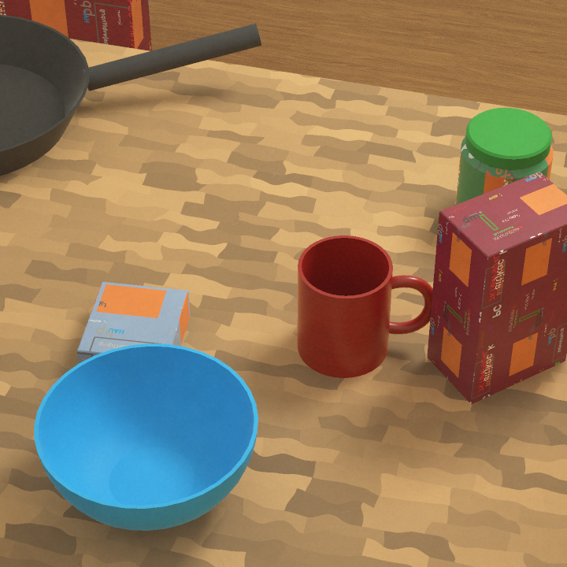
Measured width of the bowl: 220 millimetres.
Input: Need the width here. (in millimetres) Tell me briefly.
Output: The answer is 220 millimeters.
